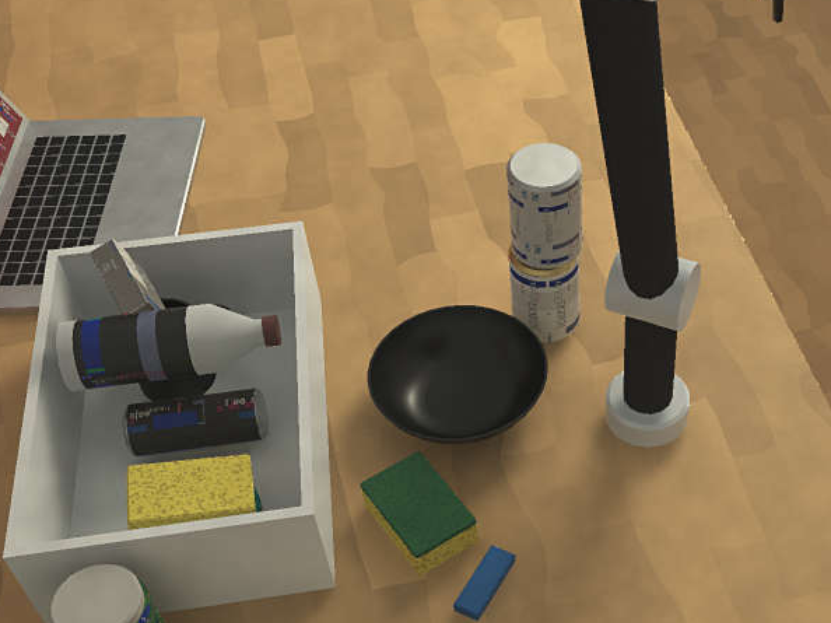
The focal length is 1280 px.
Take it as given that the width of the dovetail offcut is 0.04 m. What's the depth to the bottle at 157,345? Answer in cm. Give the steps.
Real size: about 6.4 cm
Endpoints: (164, 310), (172, 377)
Apparent size = sqrt((172 - 164)^2 + (377 - 310)^2) = 67 px
Depth = focal length * real size / apparent size = 1280 * 6.4 / 67 = 122.3 cm
